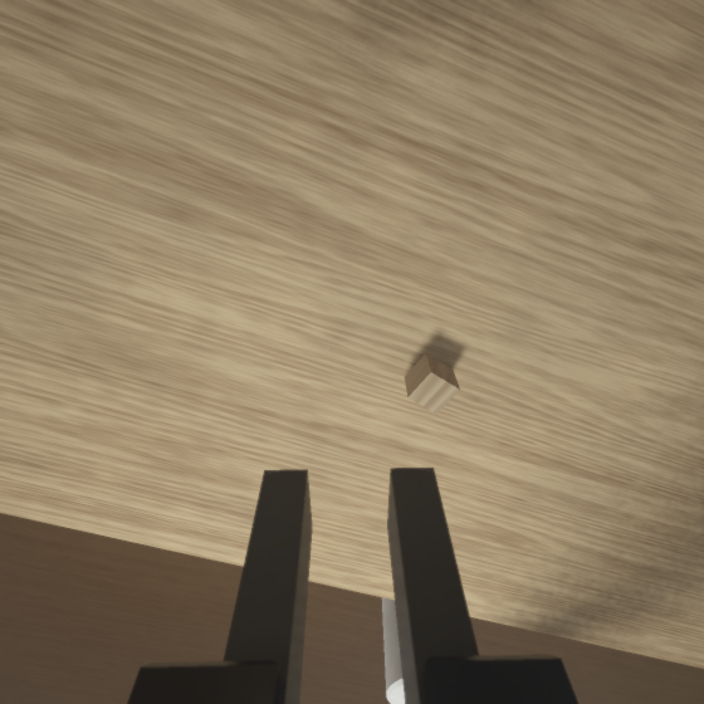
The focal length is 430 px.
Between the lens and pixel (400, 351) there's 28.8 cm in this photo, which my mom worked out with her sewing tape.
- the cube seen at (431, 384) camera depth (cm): 27.2
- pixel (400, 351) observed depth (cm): 28.8
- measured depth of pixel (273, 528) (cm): 10.8
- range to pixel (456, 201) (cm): 23.9
